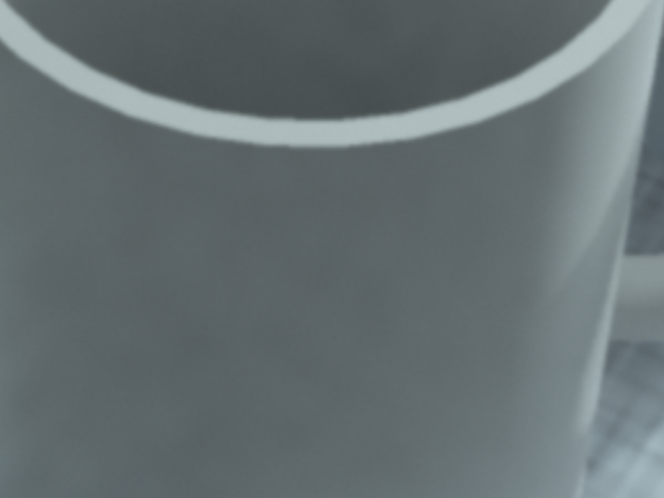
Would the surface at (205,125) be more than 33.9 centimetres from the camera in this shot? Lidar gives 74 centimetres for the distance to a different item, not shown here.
no

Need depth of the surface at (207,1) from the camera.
about 30.7 centimetres

